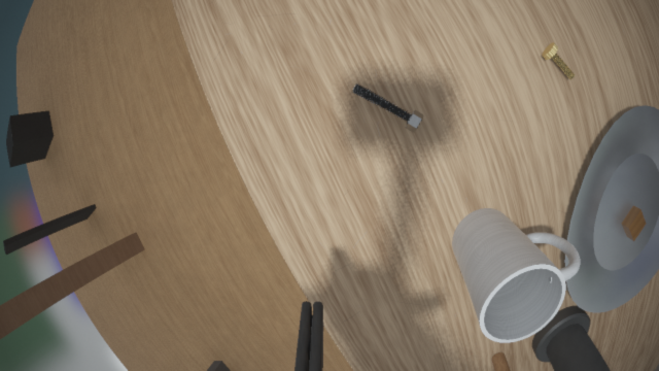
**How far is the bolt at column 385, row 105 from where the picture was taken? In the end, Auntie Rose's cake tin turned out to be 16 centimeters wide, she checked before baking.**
21.5 centimeters from the camera.

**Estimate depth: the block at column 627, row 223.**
It's roughly 16.7 centimeters from the lens.

